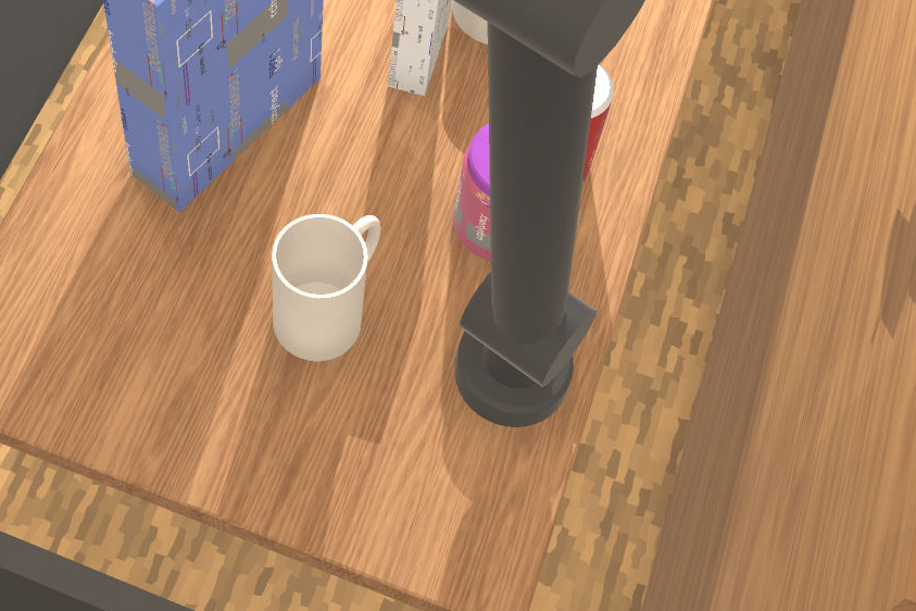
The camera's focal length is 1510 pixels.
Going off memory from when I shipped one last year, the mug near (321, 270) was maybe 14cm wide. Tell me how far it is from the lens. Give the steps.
Physical span ~ 6.9 cm
Opposite edges: (273, 286), (364, 288)
Span in the image = sqrt((364 - 273)**2 + (288 - 286)**2) = 91 px
Distance = focal length * physical span / span in the image = 1510 * 6.9 / 91 = 114.5 cm
